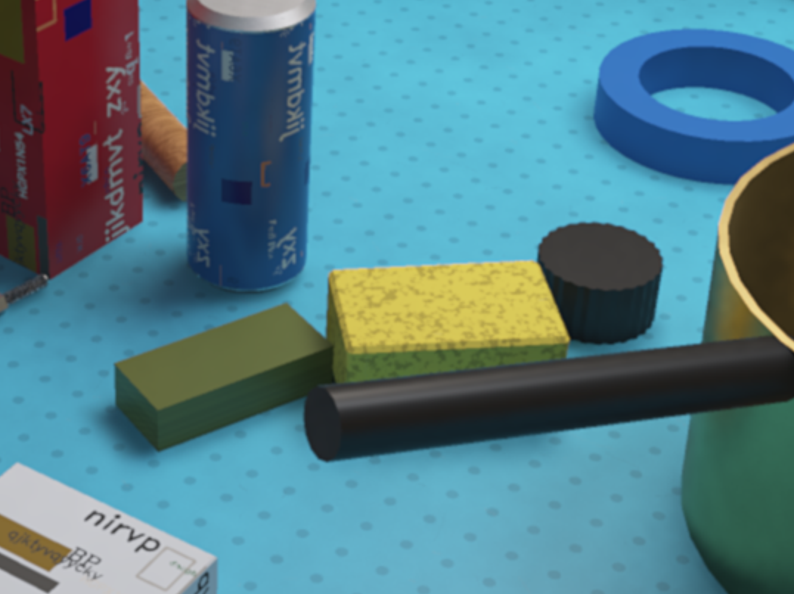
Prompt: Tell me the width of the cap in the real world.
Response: 5 centimeters

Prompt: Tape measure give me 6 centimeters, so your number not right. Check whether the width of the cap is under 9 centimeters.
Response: yes

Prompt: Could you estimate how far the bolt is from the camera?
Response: 103 centimeters

